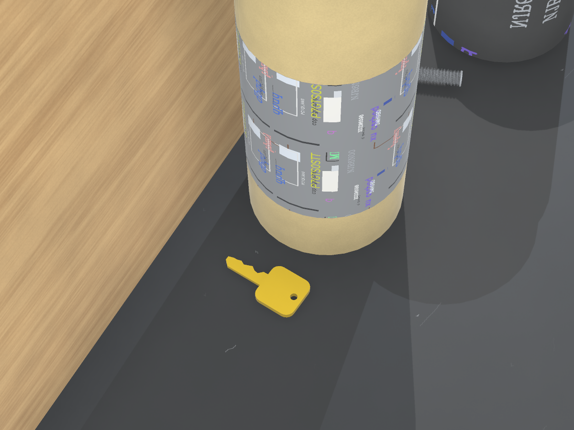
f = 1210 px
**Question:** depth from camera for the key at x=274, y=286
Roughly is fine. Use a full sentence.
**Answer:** In camera coordinates, the key at x=274, y=286 has a depth of 0.65 meters.

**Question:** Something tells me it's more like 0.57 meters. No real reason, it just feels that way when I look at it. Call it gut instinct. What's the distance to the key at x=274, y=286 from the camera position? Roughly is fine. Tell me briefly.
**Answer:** The key at x=274, y=286 is at a depth of 0.65 meters.

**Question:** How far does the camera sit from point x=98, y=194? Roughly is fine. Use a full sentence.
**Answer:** Seen from the camera, point x=98, y=194 lies at a depth of 0.57 meters.

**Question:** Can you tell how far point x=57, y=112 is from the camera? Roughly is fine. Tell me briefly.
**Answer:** The scene depth at point x=57, y=112 is 0.5 meters.

